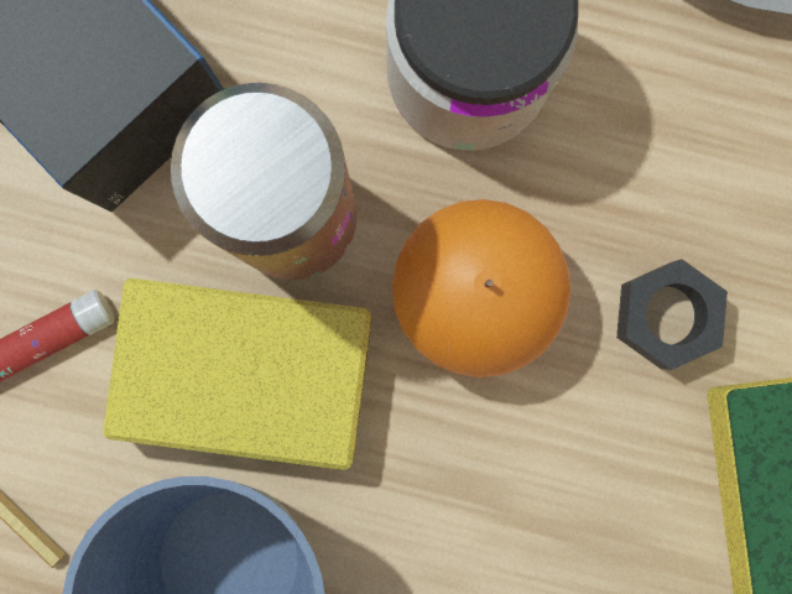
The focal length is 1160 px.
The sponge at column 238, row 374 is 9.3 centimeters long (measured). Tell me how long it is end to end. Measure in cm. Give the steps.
True span = 9.3 cm (your figure)
There's nothing to calculate: the length is 9.3 cm.
